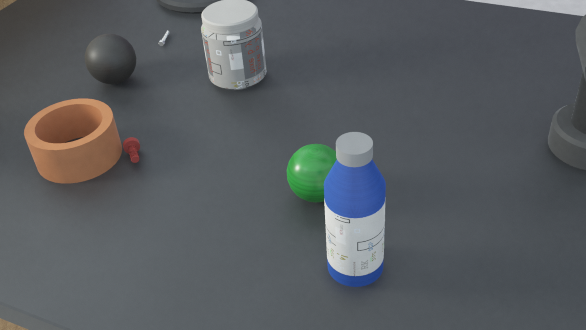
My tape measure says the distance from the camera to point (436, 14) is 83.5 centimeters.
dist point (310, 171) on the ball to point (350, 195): 10.1 centimeters
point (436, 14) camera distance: 83.5 centimeters
